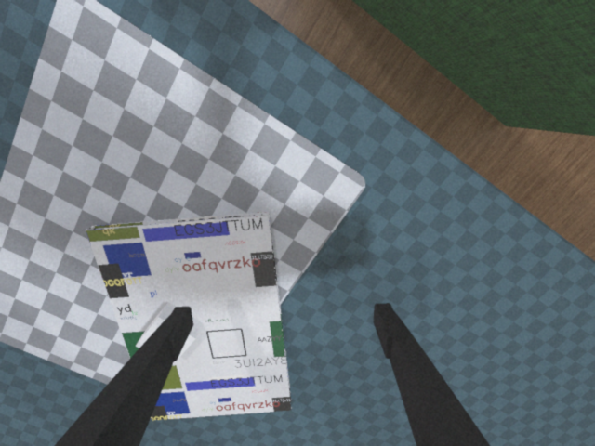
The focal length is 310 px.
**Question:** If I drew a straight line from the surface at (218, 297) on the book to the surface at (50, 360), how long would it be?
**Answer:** Roughly 6.5in.

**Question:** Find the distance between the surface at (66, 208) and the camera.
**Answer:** Roughly 8.6in.

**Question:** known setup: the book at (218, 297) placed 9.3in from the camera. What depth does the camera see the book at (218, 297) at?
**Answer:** 9.3in.

